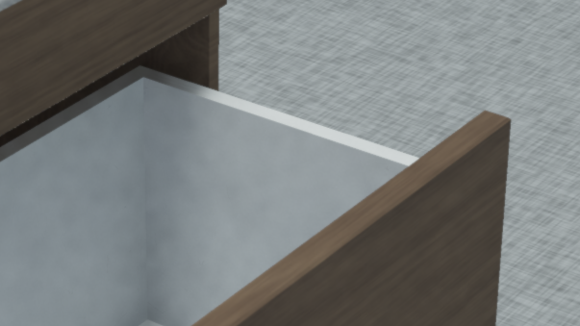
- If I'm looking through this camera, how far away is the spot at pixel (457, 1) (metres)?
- Roughly 3.756 m from the viewpoint.
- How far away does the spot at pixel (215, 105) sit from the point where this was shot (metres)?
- Roughly 0.934 m.
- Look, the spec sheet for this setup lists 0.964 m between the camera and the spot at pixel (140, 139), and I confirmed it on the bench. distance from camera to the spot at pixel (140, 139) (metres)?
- According to the information above, 0.964 m.
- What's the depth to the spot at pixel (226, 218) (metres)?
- 0.957 m.
